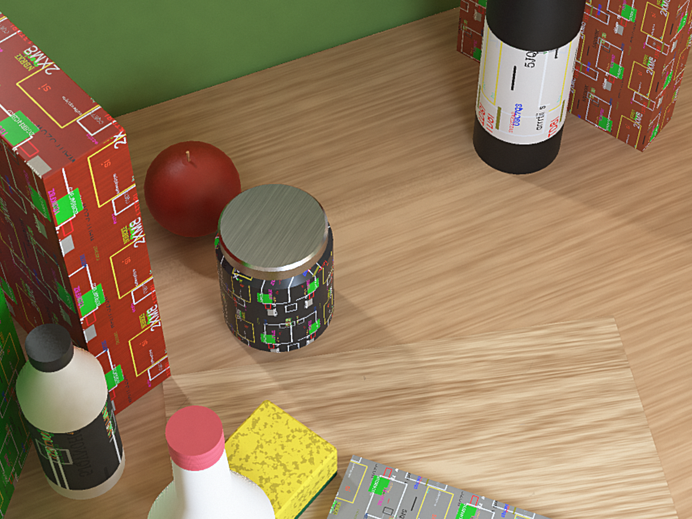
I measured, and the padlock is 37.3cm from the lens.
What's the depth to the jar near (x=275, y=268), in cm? 106.9cm
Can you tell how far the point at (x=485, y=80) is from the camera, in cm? 120cm
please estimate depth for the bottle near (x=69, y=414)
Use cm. 98.9cm
